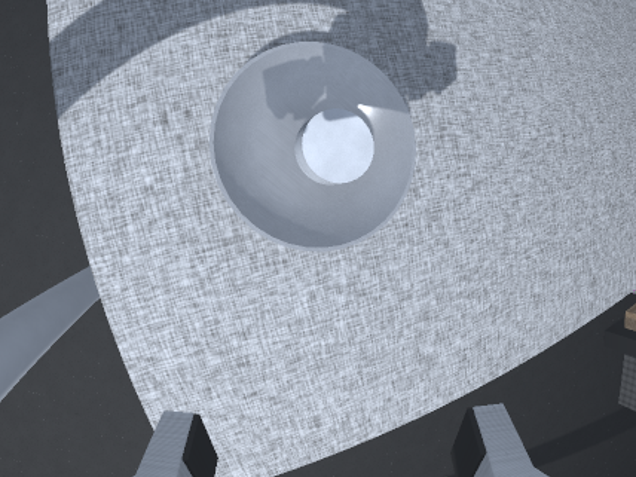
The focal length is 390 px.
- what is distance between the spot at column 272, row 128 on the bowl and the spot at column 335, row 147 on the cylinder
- 52 millimeters
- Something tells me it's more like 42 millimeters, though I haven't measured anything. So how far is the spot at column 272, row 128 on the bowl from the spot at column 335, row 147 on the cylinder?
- 52 millimeters
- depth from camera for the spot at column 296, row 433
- 328 millimeters
